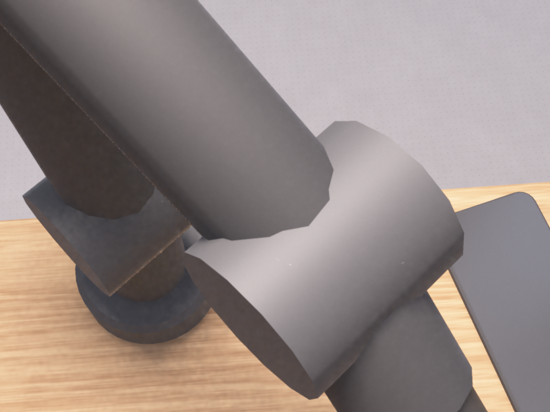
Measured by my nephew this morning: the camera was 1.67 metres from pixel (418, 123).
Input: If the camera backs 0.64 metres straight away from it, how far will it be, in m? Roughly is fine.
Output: 2.31 metres
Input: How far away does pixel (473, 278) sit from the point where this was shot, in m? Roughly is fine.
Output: about 0.64 metres
